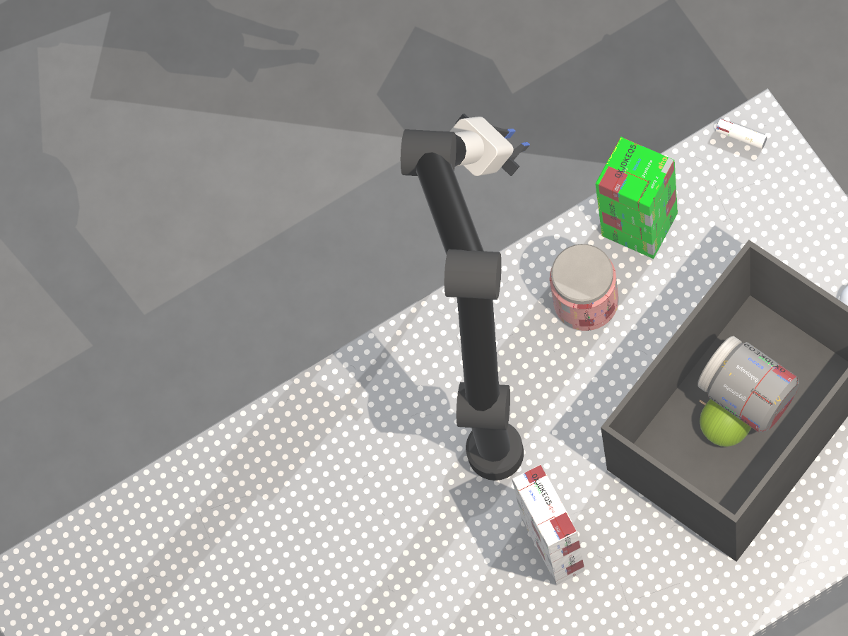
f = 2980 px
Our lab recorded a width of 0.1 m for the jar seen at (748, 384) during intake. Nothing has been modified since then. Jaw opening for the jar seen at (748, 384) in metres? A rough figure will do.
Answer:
0.1 m
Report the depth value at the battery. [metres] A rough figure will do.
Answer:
Approximately 3.5 m
